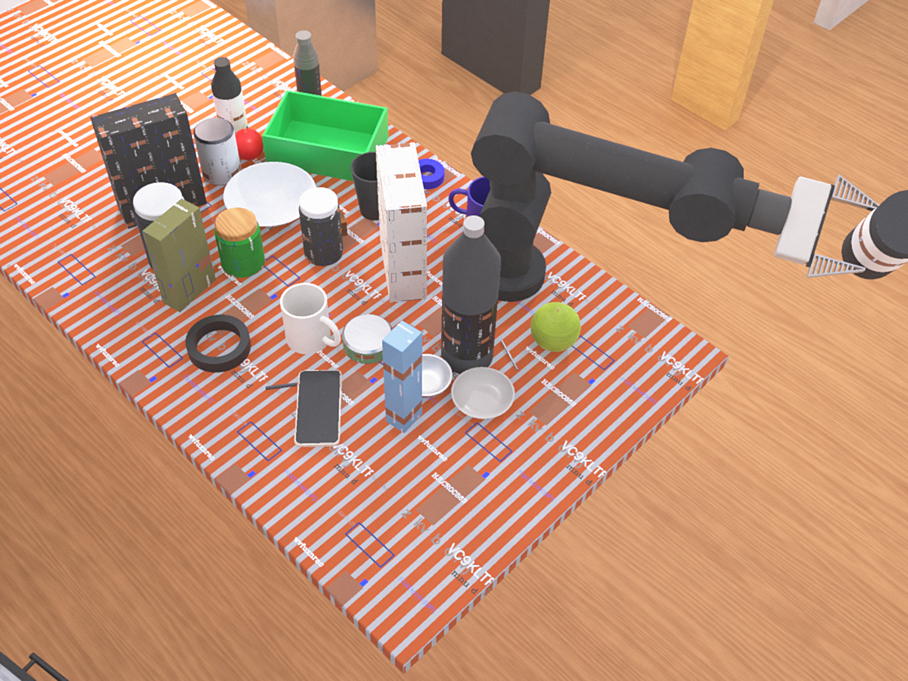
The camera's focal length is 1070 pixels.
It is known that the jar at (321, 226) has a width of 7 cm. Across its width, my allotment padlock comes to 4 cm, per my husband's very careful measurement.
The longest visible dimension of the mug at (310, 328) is 12 cm.
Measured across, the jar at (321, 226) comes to 7 cm.
